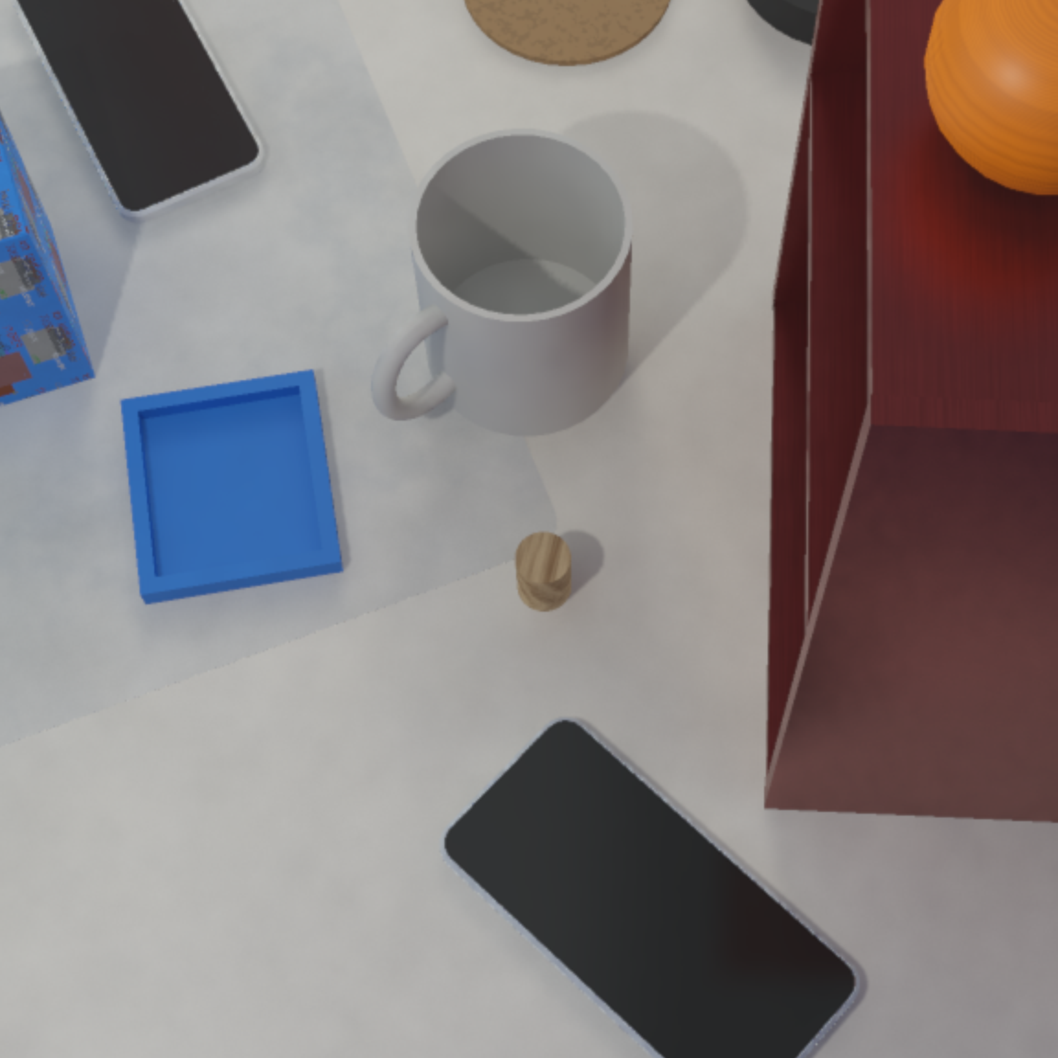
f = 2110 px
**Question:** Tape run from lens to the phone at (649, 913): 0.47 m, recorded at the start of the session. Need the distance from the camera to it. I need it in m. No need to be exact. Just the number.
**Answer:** 0.47

